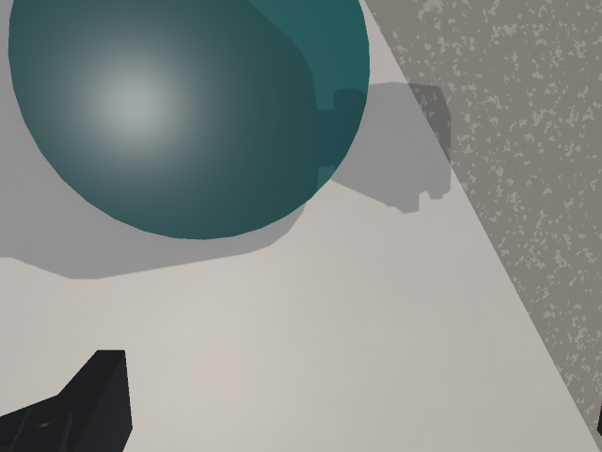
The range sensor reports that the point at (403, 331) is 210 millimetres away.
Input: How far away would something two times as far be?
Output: 420 millimetres
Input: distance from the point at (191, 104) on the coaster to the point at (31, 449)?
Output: 109 millimetres
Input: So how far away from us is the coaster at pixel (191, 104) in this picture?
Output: 172 millimetres
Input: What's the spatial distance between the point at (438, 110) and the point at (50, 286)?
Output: 133 millimetres
